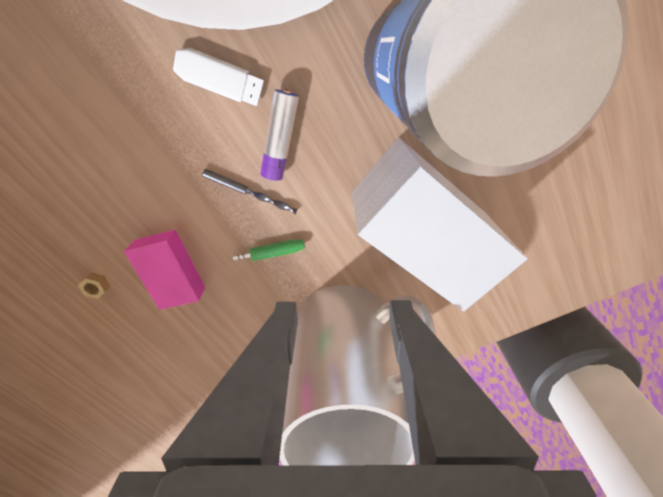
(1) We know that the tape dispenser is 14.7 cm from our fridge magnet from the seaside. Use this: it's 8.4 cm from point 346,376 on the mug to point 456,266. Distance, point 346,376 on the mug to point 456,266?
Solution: 8.4 cm
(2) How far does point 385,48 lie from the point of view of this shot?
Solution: 12.6 cm
